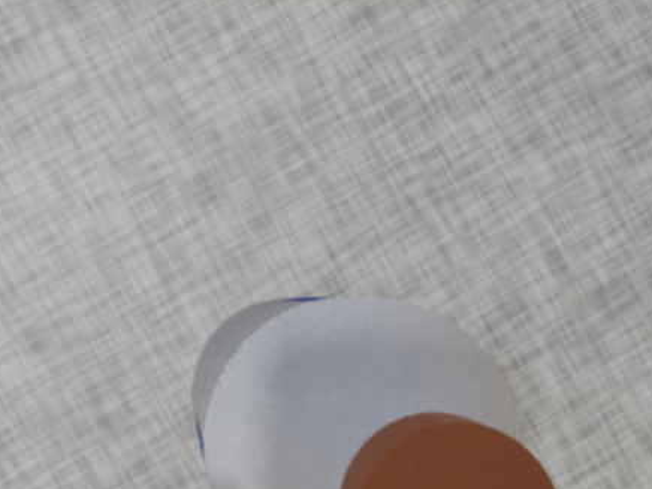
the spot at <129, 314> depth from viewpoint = 33.5 cm.
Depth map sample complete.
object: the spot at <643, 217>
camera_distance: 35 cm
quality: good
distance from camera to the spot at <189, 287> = 32.3 cm.
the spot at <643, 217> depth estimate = 35 cm.
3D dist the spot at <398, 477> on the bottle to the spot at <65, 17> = 24 cm.
